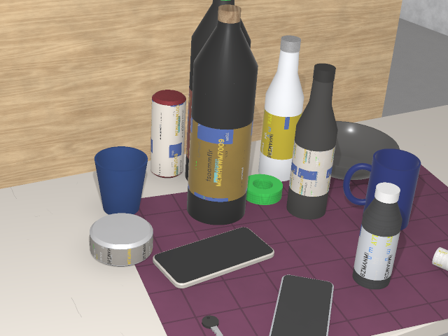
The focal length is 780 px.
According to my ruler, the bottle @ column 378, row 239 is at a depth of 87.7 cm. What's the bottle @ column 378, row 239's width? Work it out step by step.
Distance from the camera ≈ 87.7 cm (your figure)
Endpoints: (360, 232), (398, 239)
Span in the image = √((398 - 360)² + (239 - 232)²) = 39 px
True span = distance from the camera × span in the image / focal length = 87.7 × 39 / 780 = 4.4 cm
